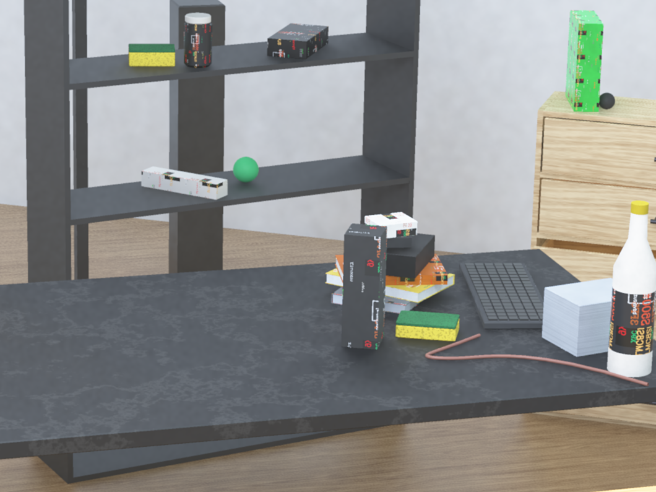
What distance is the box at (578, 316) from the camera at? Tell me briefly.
Roughly 4.09 metres from the viewpoint.
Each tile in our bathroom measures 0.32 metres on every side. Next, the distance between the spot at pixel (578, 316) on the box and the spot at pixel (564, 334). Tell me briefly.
Around 0.06 metres.
